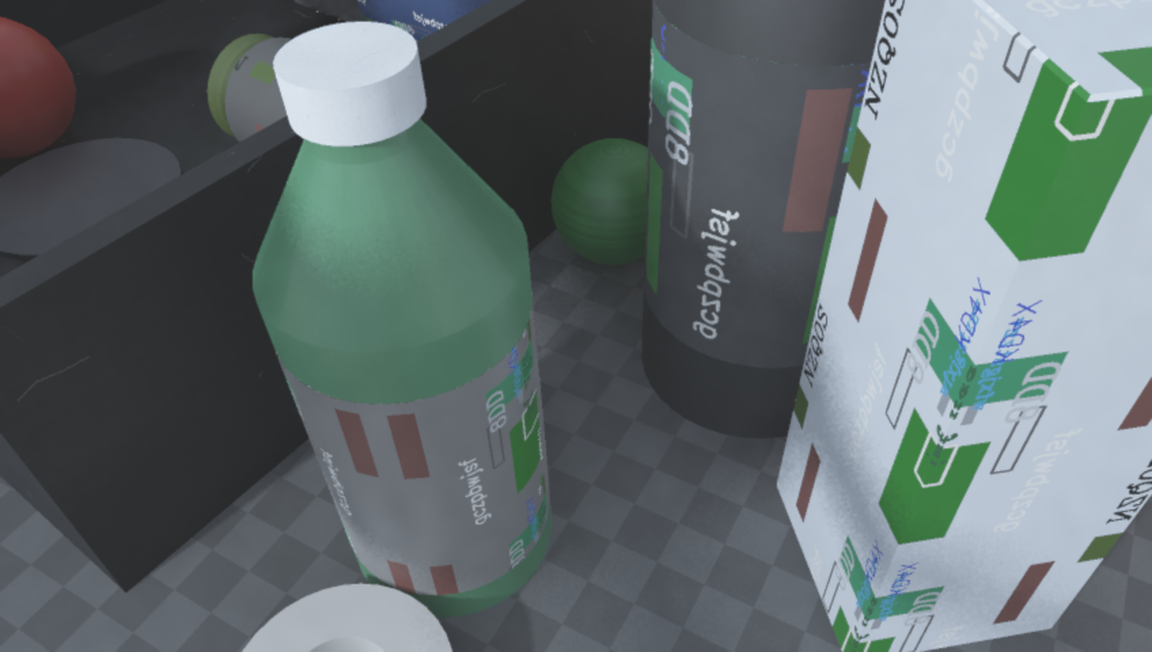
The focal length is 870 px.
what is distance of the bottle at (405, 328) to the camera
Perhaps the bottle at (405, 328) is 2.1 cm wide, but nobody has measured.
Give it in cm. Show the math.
True size: about 6.5 cm
Edges: (281, 364), (529, 269)
Size in pixels = sqrt((529 - 281)^2 + (364 - 269)^2) = 266 px
Distance from the camera = focal length * true size / size in pixels = 870 * 6.5 / 266 = 21.3 cm
